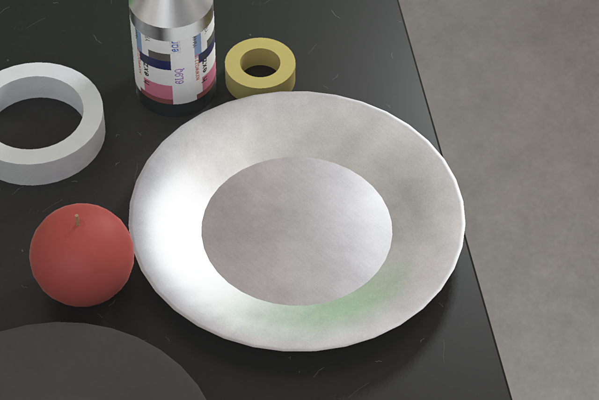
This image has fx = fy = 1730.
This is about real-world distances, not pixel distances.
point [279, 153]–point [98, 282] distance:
20.1 centimetres
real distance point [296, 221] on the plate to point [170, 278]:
11.1 centimetres
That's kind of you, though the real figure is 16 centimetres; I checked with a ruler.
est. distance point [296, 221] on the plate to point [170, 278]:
16 centimetres
